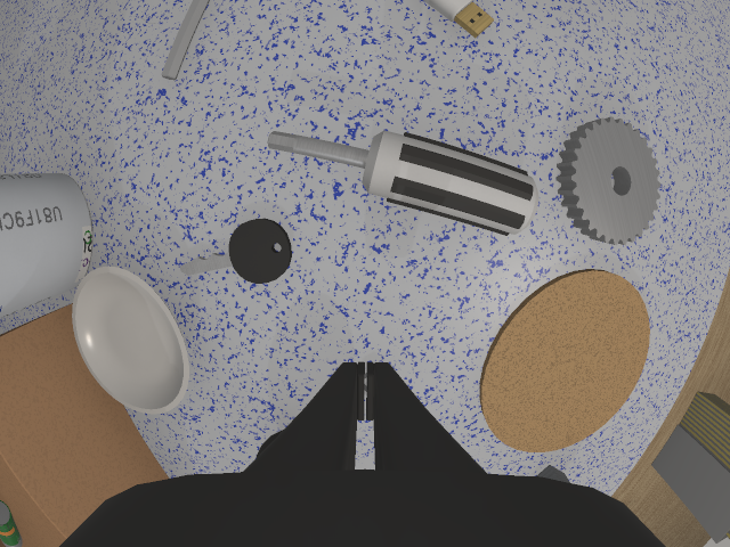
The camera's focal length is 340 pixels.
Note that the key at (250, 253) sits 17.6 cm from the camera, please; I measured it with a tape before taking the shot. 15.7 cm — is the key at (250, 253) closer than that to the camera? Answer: No
